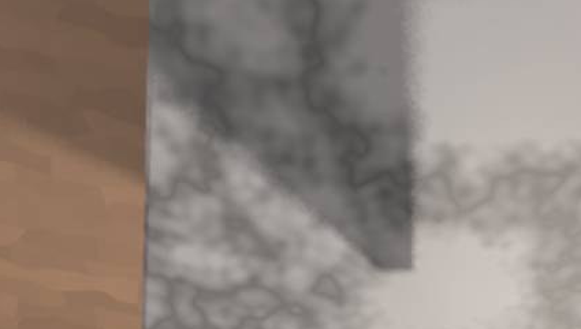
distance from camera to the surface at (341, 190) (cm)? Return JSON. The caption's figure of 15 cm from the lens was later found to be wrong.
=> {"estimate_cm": 14}
